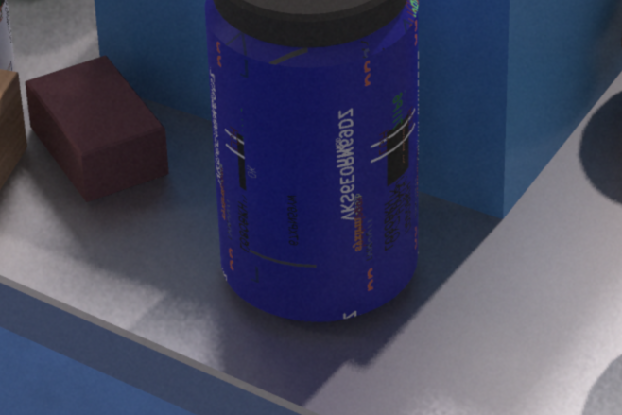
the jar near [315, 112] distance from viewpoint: 37.1 inches.
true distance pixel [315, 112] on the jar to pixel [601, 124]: 8.2 inches.
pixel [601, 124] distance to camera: 43.7 inches.
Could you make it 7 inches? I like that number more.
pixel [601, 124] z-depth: 43.7 inches.
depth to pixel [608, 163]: 42.9 inches.
